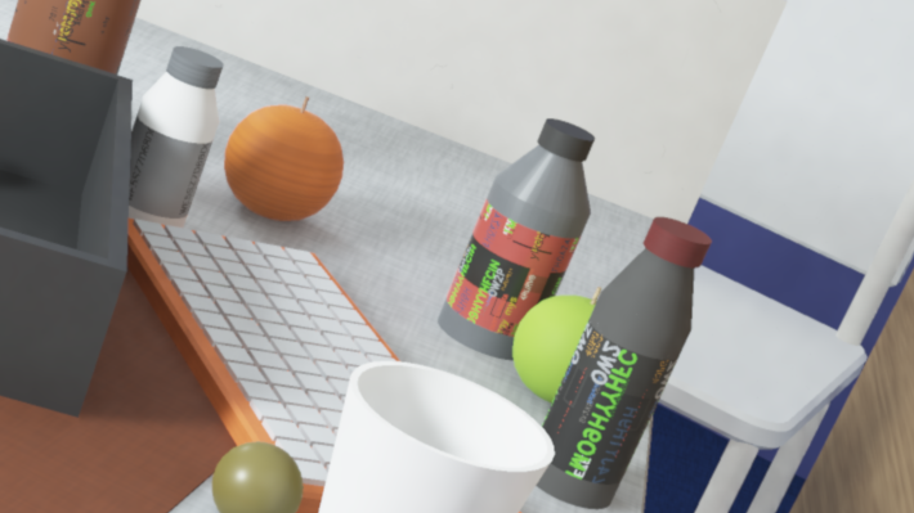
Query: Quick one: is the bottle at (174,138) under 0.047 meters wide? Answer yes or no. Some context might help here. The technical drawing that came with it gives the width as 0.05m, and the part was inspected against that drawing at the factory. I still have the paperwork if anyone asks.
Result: no
